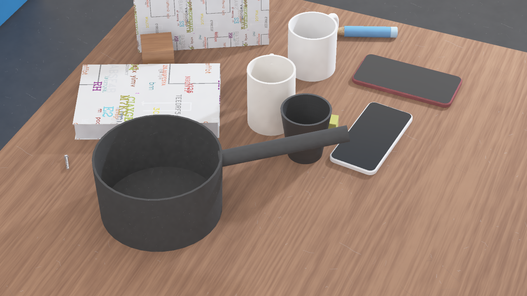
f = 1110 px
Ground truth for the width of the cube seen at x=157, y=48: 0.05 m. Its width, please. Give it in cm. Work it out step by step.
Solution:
Real span ≈ 5.0 cm (as stated)
No estimate is needed, so the answer is 5.0 cm.
